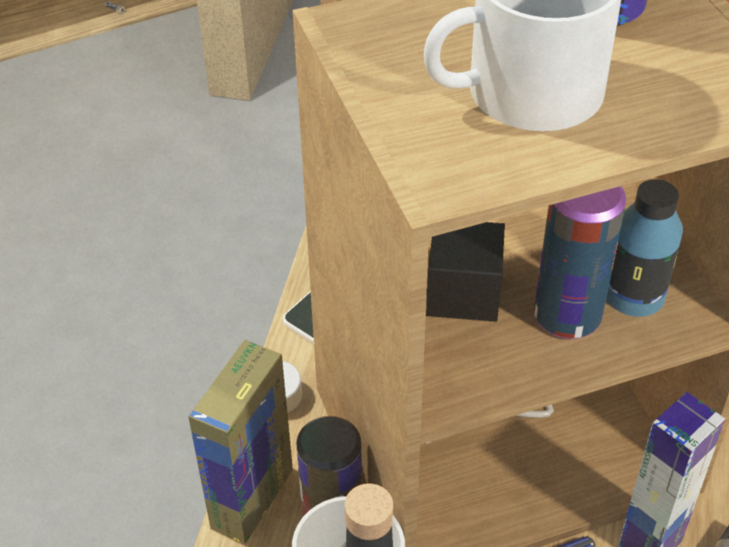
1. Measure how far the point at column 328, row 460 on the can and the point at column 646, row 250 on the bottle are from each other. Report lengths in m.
0.3
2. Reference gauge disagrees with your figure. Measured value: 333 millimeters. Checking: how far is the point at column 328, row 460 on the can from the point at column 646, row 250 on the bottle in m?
0.333
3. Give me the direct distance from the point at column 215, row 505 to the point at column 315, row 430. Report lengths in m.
0.139
